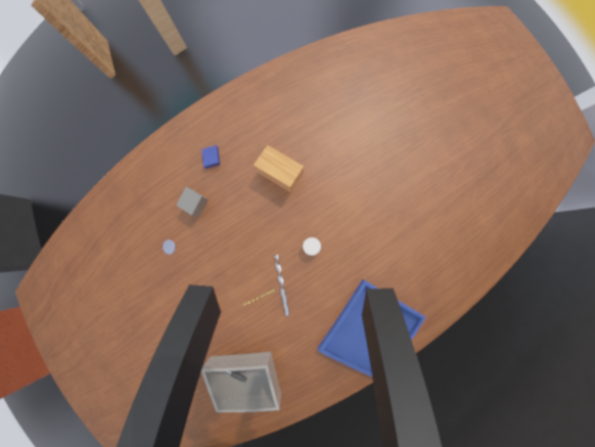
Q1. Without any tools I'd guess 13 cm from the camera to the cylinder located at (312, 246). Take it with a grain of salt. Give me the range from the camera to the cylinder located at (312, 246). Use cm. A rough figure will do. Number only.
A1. 36

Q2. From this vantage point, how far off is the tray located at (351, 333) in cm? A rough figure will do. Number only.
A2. 37

